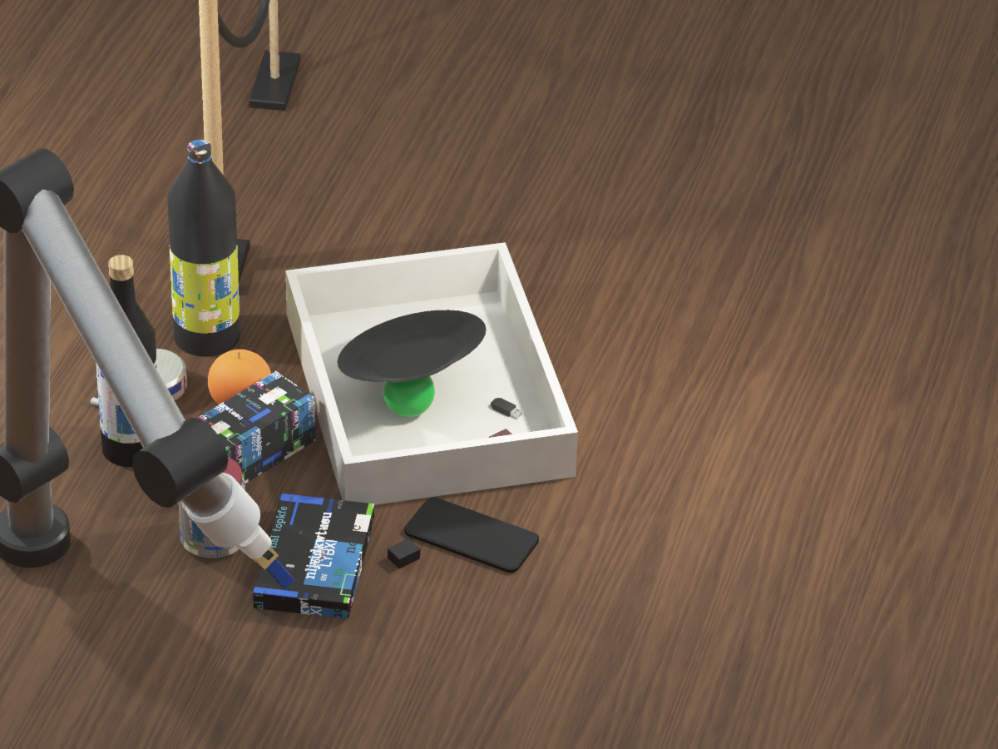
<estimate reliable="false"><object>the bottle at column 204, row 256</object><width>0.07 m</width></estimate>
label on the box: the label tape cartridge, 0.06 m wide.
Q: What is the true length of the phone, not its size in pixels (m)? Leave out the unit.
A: 0.16
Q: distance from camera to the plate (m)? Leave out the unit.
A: 4.79
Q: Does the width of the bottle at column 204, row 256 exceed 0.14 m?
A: No.
